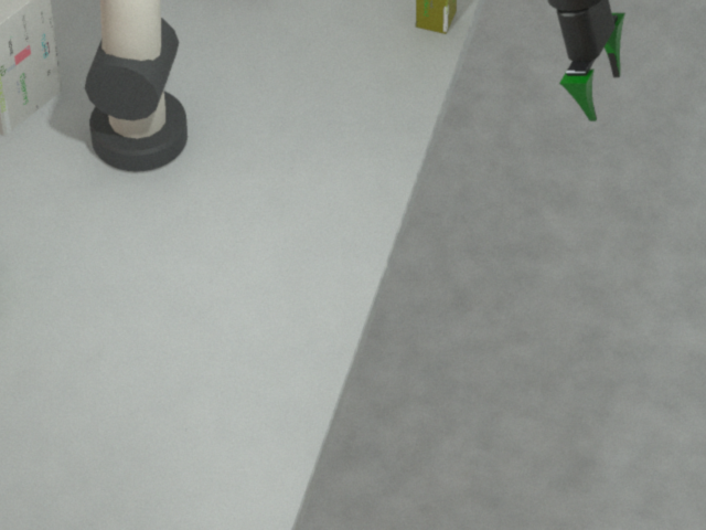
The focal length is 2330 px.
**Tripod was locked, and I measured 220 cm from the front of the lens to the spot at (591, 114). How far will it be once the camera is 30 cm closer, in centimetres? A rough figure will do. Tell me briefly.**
Going by the figure you gave, it's 190 cm.

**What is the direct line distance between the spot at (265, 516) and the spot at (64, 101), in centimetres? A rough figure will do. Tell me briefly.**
Straight line: 57 cm.

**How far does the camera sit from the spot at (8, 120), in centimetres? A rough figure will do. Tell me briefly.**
The camera is 241 cm from the spot at (8, 120).

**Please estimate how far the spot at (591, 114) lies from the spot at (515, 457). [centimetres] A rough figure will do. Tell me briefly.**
I get 91 cm.

